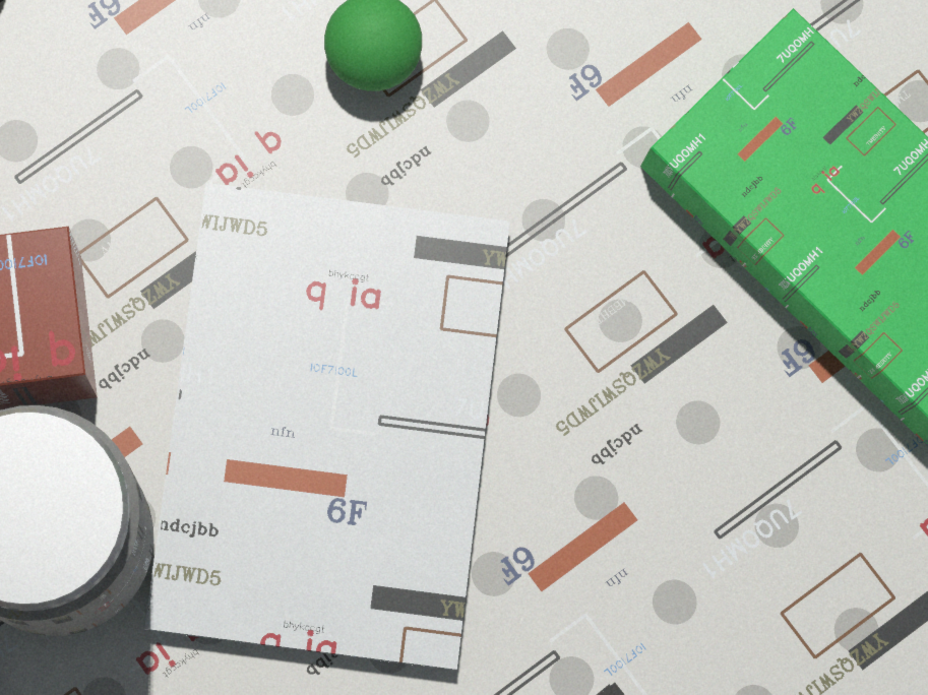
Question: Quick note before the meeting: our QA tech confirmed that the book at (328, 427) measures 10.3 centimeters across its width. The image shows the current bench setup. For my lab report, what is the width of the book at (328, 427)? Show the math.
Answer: True size = 10.3 cm (given)
No estimate is needed, so the answer is 10.3 cm.
